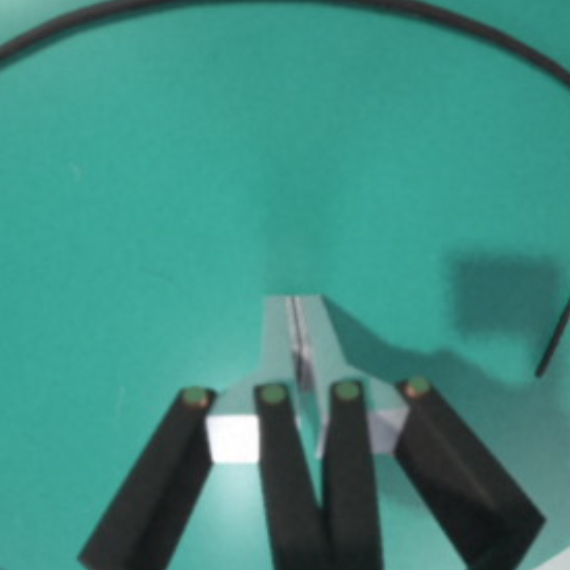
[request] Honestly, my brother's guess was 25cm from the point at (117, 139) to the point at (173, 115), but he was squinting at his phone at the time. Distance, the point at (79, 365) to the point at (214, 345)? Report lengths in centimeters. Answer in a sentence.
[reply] The 3D distance between the point at (79, 365) and the point at (214, 345) comes to 4.7cm.
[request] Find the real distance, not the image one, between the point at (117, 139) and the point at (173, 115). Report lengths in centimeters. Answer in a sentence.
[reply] The Euclidean distance from the point at (117, 139) to the point at (173, 115) measures 1.5cm.
